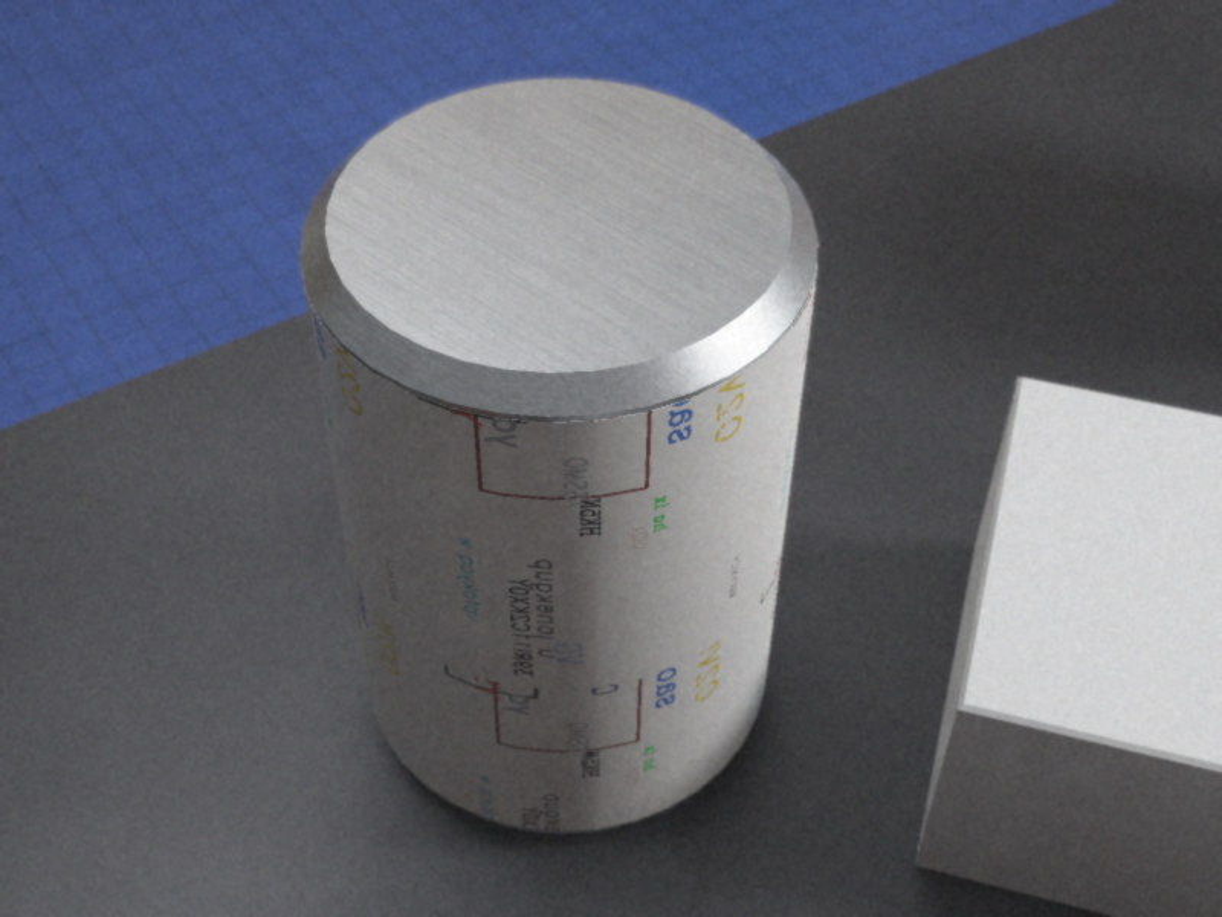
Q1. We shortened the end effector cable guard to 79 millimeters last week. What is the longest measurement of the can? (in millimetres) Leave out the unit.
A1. 125

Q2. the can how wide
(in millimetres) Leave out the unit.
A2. 70

